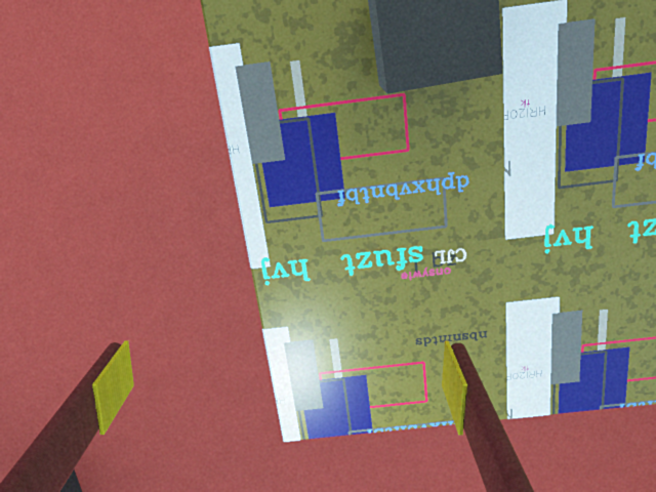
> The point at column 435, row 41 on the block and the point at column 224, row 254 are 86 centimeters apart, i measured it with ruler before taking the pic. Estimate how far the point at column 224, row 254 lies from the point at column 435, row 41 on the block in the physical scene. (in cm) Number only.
86
